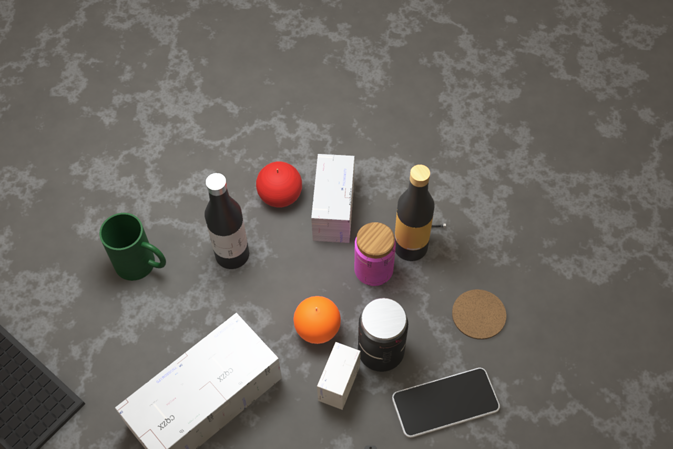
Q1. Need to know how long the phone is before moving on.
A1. 16 cm

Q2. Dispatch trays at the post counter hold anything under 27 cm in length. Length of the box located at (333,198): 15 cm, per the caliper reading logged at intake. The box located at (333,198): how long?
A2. 15 cm

